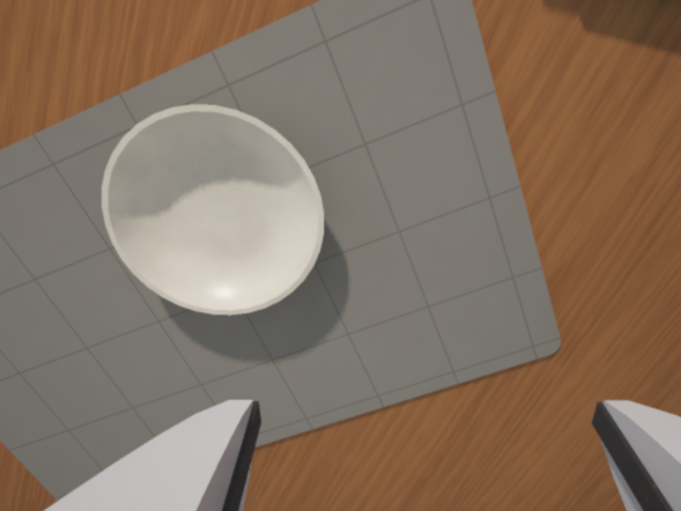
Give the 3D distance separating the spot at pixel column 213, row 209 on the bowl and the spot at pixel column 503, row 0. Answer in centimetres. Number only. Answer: 17.9
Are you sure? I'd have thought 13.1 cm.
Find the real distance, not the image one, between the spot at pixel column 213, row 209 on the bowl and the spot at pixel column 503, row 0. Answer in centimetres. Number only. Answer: 17.9
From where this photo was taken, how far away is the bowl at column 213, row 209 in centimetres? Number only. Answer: 26.2
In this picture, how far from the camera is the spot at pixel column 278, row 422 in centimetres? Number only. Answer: 32.8
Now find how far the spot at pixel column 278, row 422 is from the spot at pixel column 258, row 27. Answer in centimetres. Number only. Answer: 24.6
